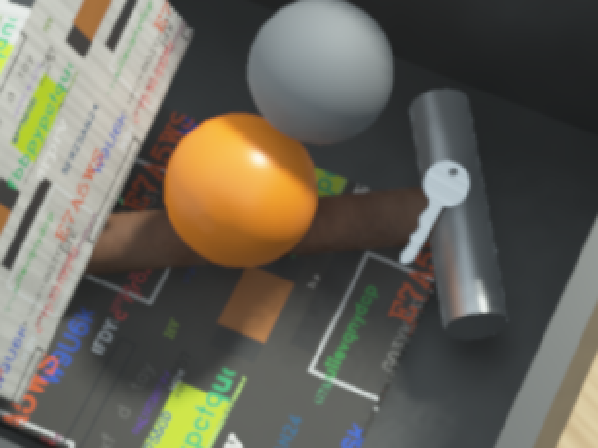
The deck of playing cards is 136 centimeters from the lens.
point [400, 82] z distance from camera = 74 centimeters
